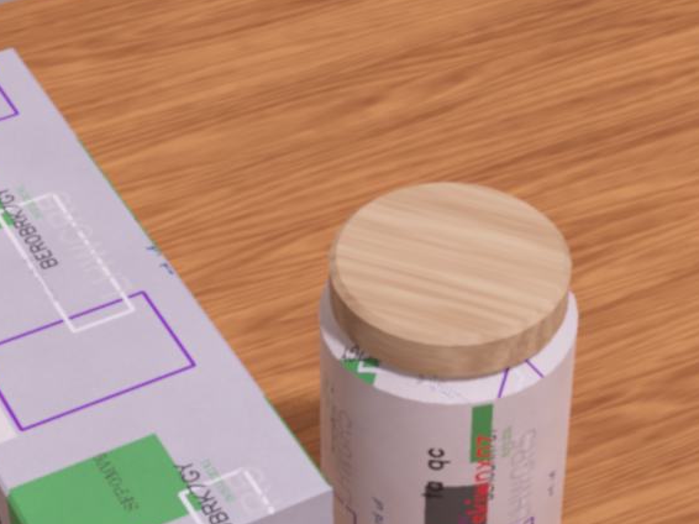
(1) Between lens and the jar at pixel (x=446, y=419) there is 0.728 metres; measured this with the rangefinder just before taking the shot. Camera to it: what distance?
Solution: 0.728 metres from the camera.
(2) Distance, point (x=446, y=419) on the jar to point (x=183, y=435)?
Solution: It comes to 0.202 metres.
